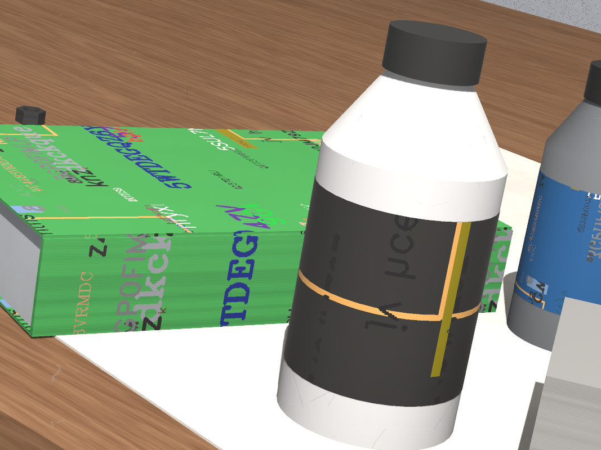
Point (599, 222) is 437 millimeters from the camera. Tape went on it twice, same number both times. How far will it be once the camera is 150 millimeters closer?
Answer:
It works out to 287 millimeters.
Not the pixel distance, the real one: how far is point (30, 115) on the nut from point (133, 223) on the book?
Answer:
It comes to 199 millimeters.
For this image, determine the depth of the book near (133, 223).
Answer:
410 millimeters.
